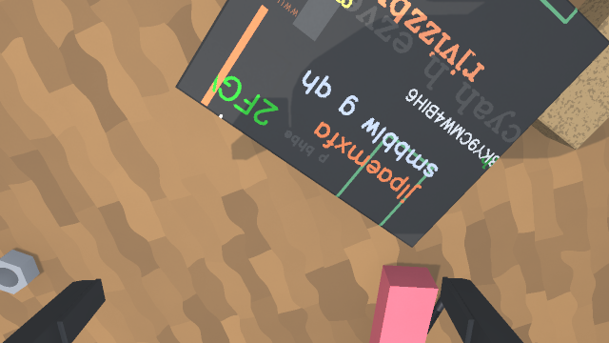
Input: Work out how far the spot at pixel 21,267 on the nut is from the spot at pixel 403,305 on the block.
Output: About 20.4 cm, straight-line.
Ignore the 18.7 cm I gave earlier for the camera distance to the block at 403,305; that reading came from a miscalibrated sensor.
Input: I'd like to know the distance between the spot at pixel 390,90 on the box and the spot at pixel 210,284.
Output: It comes to 15.5 cm.
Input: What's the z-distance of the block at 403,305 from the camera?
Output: Estimated at 19.4 cm.
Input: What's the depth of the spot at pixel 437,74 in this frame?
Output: I'd estimate 11.2 cm.
